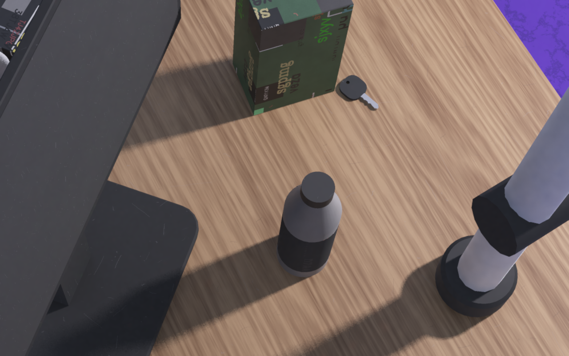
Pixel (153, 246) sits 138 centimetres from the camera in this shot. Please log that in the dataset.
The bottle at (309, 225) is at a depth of 125 centimetres.
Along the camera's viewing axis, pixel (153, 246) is 138 centimetres out.
